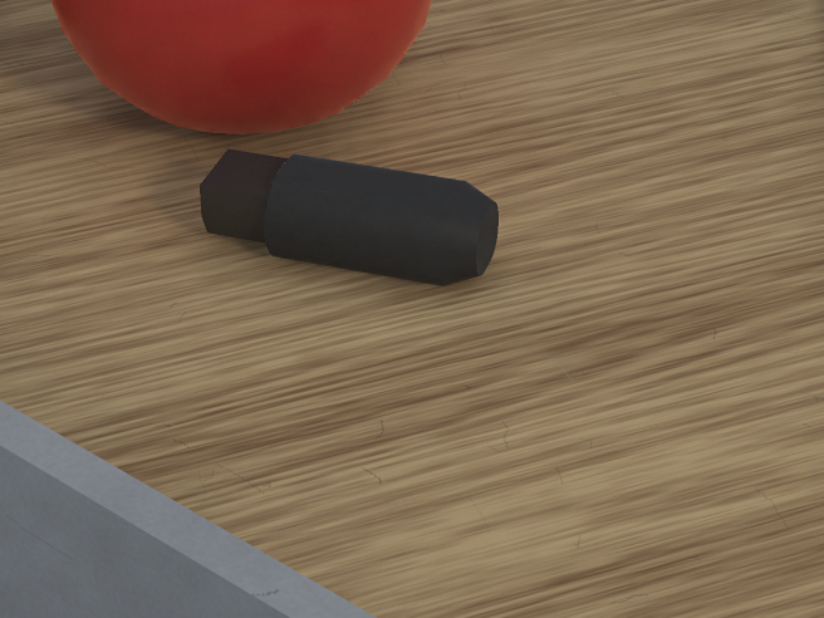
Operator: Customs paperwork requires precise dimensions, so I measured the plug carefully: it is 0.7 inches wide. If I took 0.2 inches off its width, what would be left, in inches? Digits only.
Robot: 0.5
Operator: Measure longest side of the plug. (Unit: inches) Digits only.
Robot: 2
